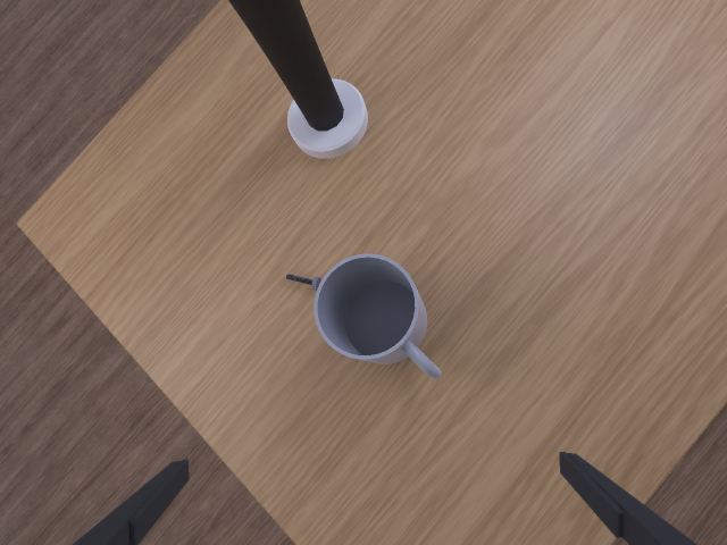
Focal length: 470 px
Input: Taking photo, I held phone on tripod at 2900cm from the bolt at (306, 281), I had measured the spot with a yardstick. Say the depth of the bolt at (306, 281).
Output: About 48.8cm, going by the photo. Is 2900cm a typo?
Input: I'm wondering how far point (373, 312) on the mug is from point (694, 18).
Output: 44.6cm.
